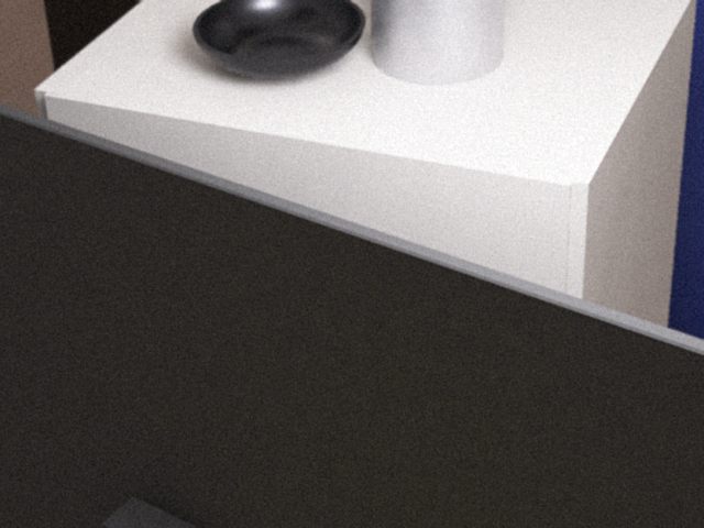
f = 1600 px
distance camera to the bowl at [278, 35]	97.1cm
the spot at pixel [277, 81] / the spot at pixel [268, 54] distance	2.9cm
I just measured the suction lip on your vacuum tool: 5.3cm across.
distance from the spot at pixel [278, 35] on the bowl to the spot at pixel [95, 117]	12.8cm
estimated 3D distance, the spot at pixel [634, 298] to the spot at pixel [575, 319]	41.5cm
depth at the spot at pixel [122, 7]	289.9cm
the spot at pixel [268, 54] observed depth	95cm
